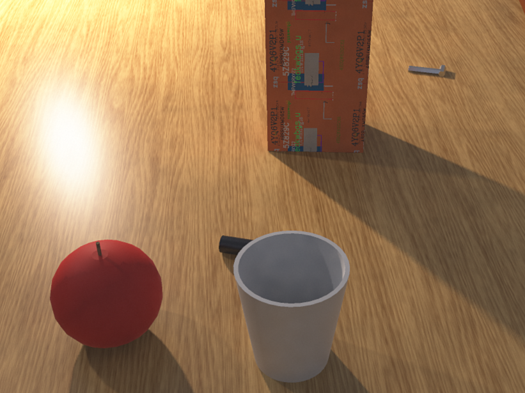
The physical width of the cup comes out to 6.6cm.
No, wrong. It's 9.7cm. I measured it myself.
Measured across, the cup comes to 9.7cm.
